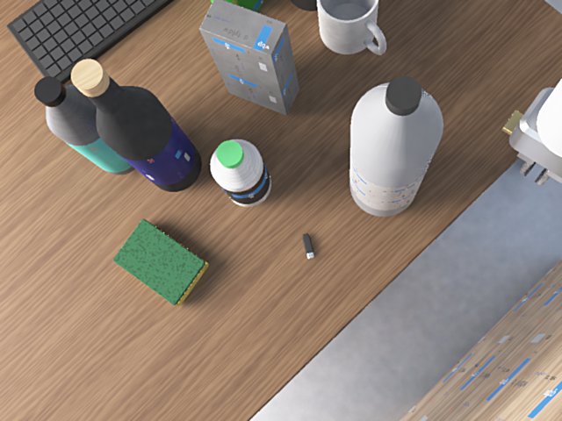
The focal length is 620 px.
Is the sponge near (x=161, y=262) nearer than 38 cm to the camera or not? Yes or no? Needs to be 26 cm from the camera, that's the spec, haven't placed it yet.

No

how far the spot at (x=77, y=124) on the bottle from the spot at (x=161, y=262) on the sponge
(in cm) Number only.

21

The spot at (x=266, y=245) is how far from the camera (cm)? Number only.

83

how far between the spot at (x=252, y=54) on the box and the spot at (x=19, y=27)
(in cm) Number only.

42

